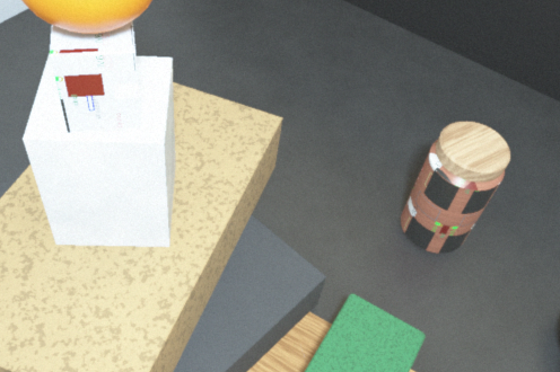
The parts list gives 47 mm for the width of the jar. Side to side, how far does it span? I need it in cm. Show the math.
Real span ≈ 4.7 cm, as given
No estimate is needed, so the answer is 4.7 cm.
